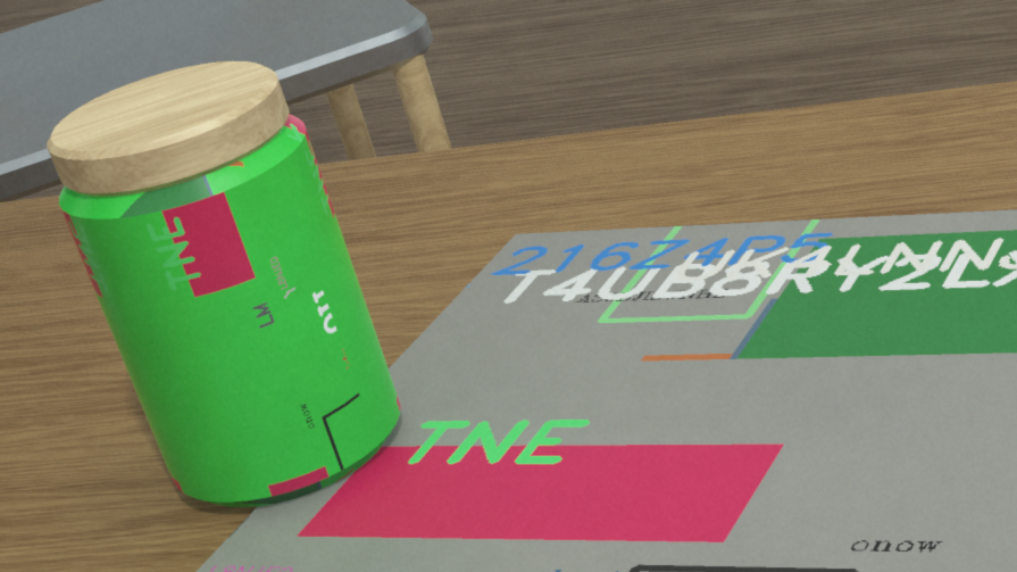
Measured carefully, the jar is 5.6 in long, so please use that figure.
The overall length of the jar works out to 5.6 in.
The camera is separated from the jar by 25.3 in.
